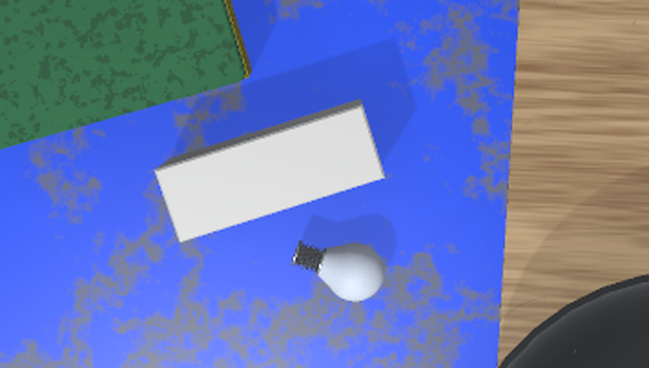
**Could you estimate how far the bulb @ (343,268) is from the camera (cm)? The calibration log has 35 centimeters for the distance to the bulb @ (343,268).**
Depth: 35 centimeters.

